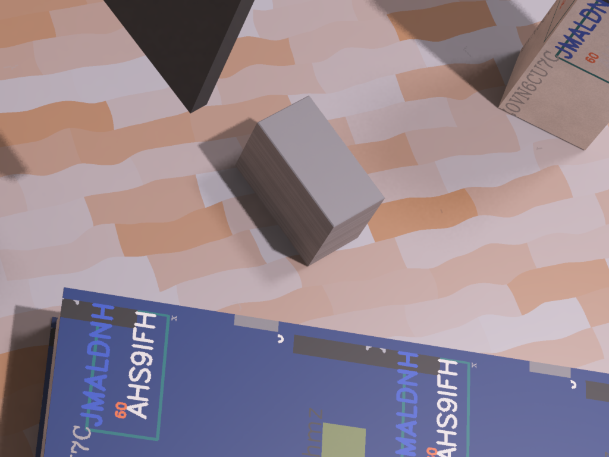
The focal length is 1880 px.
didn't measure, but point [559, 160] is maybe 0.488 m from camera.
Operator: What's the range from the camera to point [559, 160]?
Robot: 0.886 m
